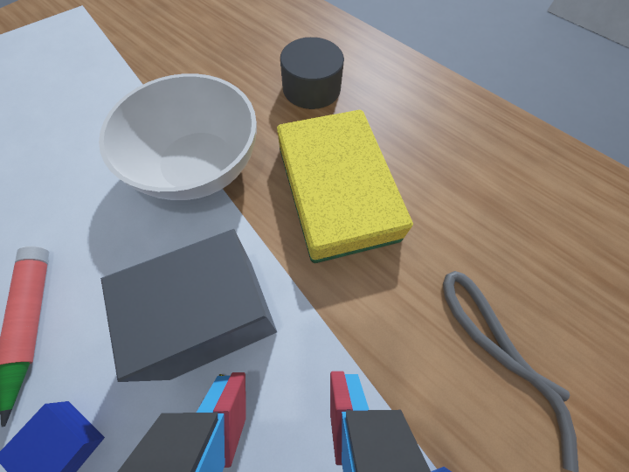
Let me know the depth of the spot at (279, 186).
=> It's about 23.6 cm away.
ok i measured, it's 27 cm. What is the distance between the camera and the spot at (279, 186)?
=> 27 cm from the camera.
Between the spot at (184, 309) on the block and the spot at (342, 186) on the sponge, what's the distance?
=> I get 13.9 cm.
